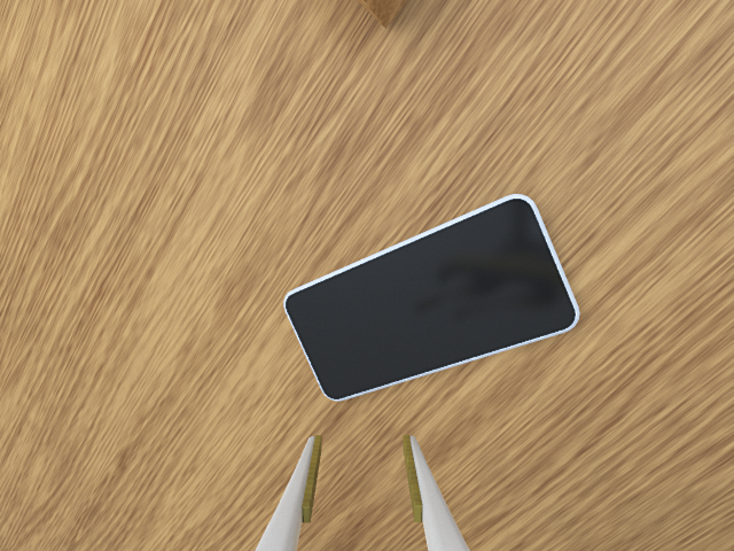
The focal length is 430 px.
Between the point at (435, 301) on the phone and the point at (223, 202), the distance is 5.7 inches.
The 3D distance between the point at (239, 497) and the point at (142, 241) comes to 7.7 inches.
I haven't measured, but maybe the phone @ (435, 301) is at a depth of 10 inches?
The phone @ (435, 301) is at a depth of 9.2 inches.
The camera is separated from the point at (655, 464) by 8.7 inches.
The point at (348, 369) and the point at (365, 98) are 6 inches apart.
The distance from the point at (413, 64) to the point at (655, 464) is 9.4 inches.
